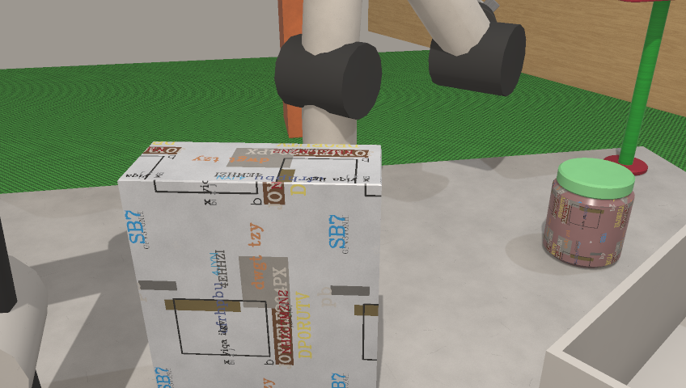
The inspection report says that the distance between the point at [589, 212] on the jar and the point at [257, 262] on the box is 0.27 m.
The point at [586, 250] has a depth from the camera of 0.447 m.
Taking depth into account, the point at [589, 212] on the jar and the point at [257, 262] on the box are 0.27 m apart.
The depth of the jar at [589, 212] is 0.434 m.
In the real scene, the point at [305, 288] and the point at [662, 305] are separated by 0.212 m, point to point.
